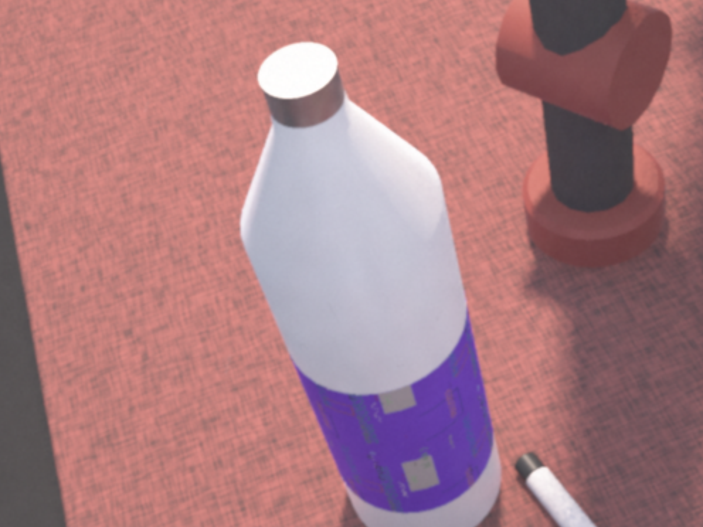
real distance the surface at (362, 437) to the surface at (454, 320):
7.9cm
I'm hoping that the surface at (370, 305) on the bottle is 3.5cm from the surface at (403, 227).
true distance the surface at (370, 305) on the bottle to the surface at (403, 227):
3.6cm
